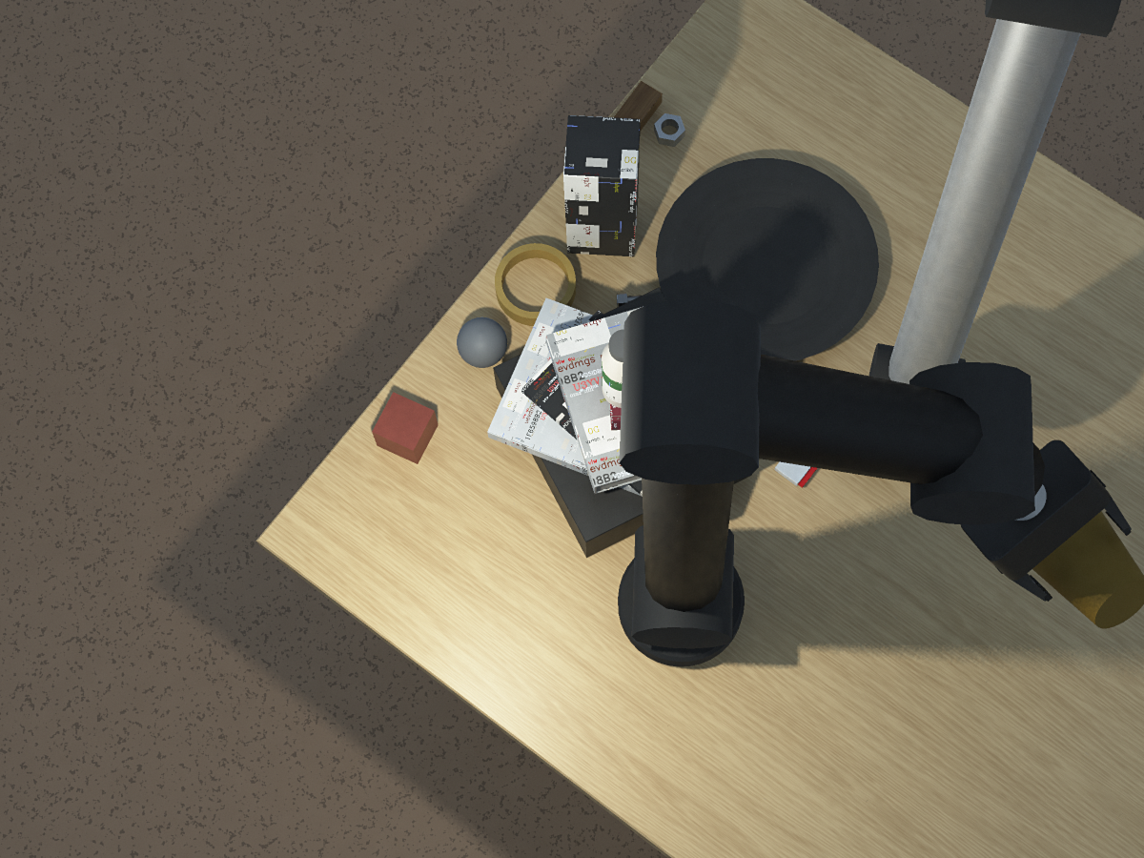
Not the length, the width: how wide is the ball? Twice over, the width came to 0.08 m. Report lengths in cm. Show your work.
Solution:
Physical size ≈ 8.0 cm (from the question)
Answer: 8.0 cm
